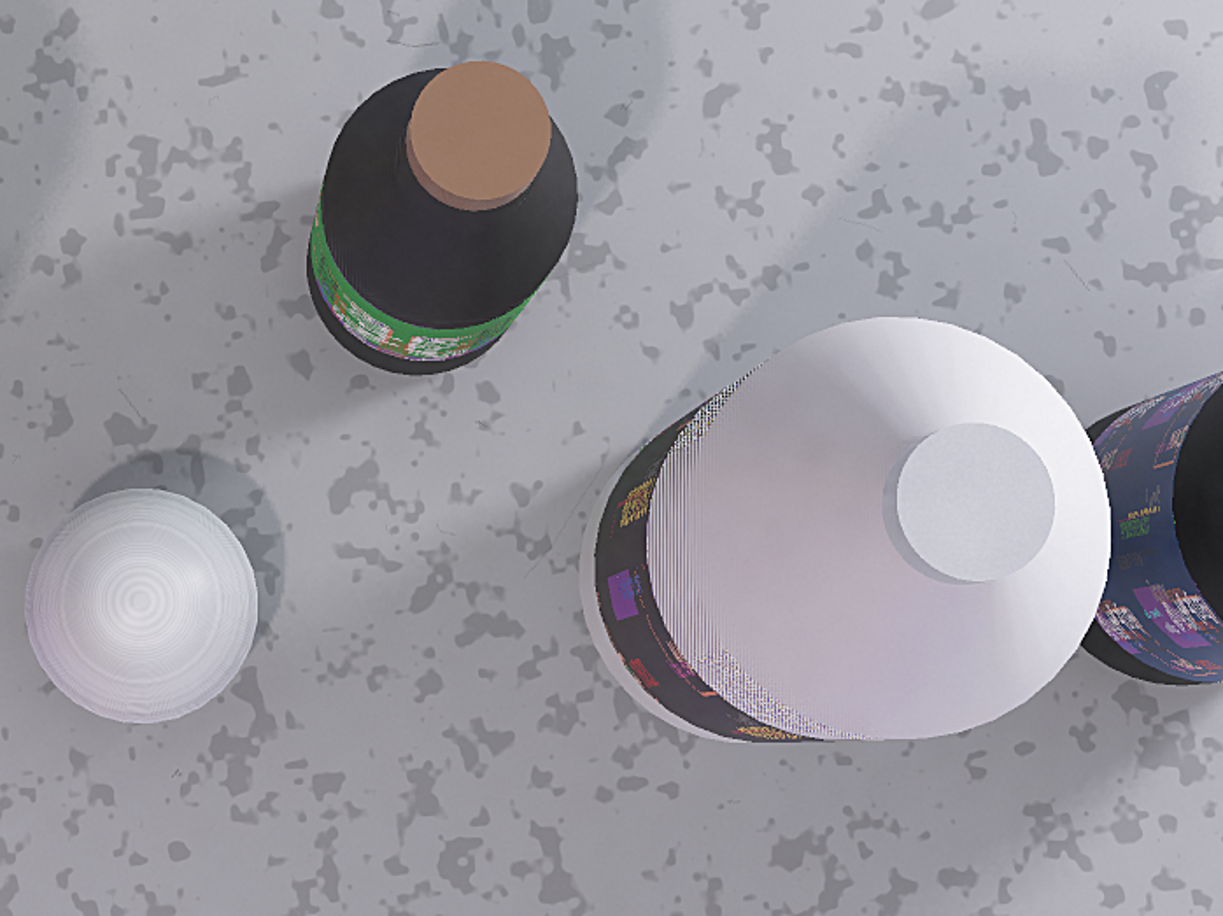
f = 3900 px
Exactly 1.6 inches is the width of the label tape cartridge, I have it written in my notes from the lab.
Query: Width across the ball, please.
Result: approximately 2.3 inches
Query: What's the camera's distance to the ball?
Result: approximately 38.7 inches
